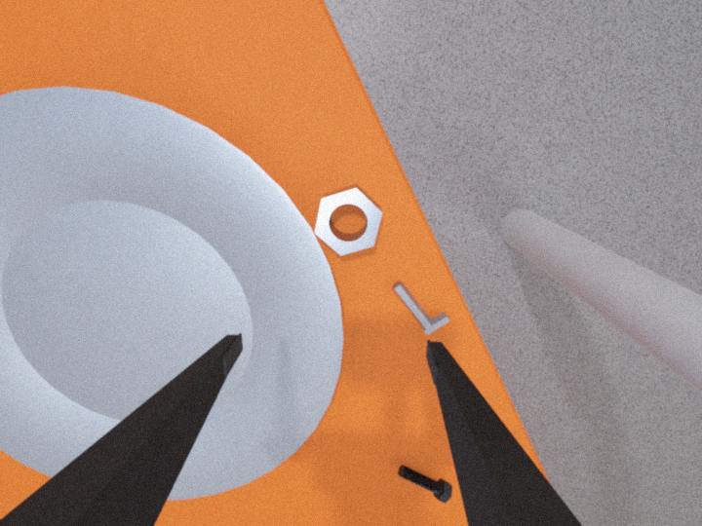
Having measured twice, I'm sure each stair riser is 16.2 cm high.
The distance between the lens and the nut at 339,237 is 20.9 cm.
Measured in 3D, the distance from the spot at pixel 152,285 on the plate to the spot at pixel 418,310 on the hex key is 15.9 cm.
